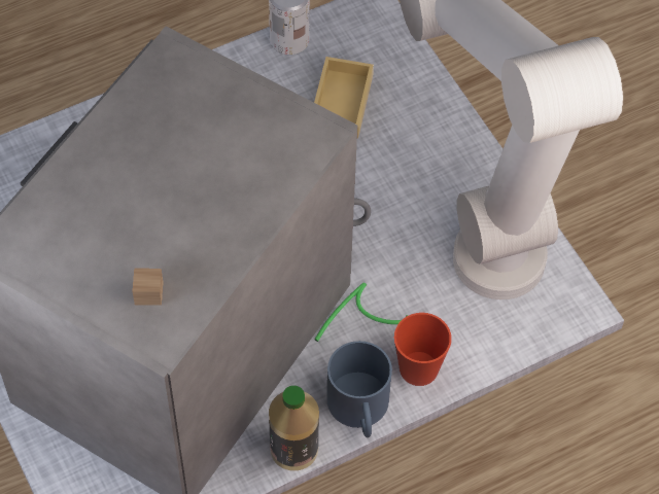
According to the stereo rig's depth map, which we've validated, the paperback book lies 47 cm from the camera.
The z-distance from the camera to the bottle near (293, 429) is 230 cm.
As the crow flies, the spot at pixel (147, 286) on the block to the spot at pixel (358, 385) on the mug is 52 cm.
